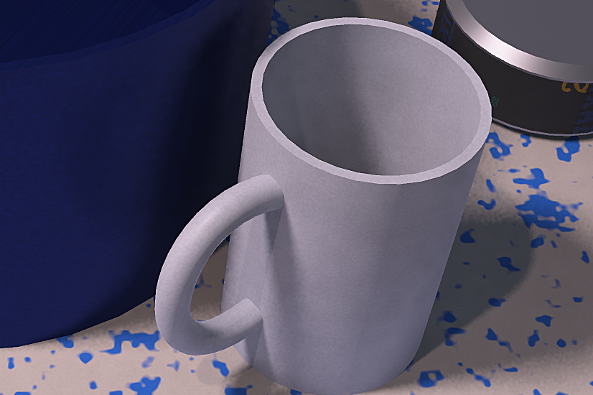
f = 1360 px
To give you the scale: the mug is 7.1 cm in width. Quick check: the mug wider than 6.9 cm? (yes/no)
Yes
